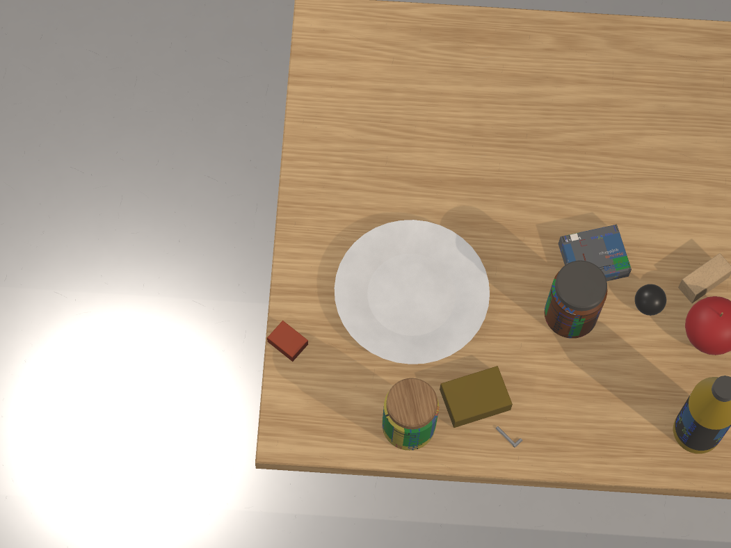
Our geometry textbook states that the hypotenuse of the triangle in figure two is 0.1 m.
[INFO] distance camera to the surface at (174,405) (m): 3.16
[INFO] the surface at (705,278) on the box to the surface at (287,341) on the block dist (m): 0.57
